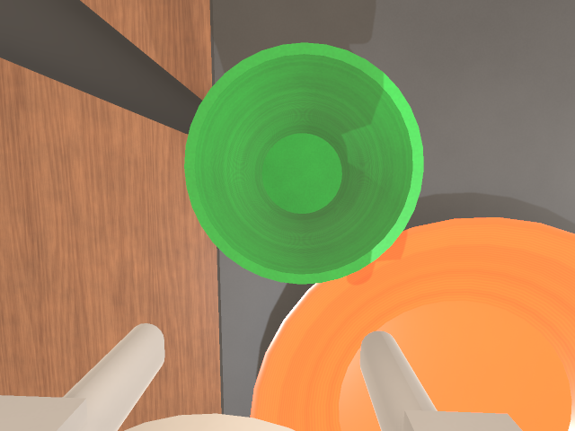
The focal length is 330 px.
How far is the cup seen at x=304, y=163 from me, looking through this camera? 17 centimetres
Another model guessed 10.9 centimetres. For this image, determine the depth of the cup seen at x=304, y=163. 17 centimetres
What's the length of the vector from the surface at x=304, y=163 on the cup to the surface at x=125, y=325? 86.4 centimetres
